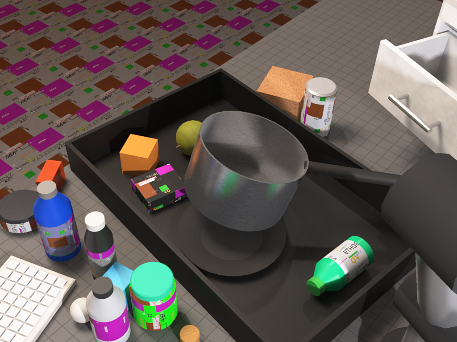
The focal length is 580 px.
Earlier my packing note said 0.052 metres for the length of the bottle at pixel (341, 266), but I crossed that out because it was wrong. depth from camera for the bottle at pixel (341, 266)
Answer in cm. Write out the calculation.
True span: about 12.9 cm
Opposite edges: (309, 291), (368, 244)
Span in pixels = sqrt((368 - 309)^2 + (291 - 244)^2) = 75 px
Depth = focal length * true span / span in pixels = 580 * 12.9 / 75 = 99.8 cm
